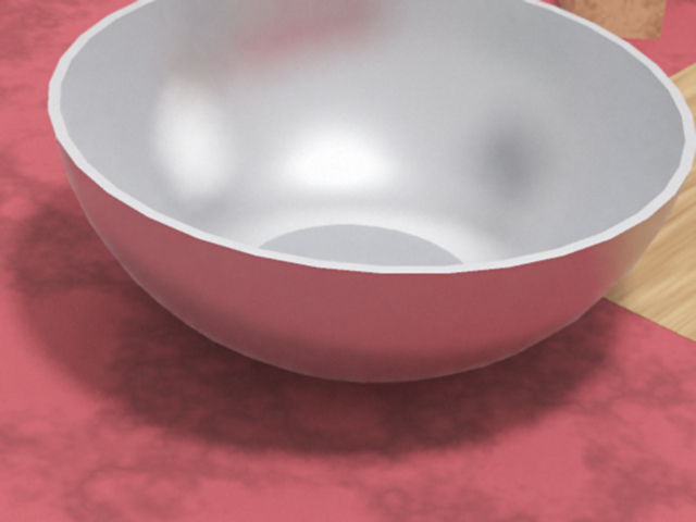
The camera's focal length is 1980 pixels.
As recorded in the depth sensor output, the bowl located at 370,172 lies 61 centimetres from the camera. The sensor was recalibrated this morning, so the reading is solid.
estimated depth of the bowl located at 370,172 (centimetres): 61
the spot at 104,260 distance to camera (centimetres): 58
